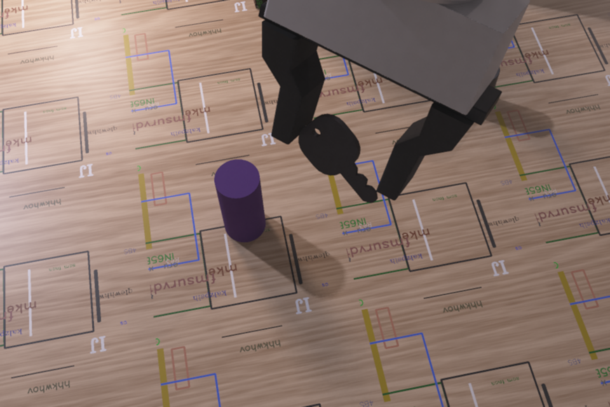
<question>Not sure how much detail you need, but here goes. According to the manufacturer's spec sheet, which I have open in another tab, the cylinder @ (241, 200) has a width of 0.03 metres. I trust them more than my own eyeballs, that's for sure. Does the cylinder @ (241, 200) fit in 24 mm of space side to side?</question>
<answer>No</answer>
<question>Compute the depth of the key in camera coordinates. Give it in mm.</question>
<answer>296 mm</answer>
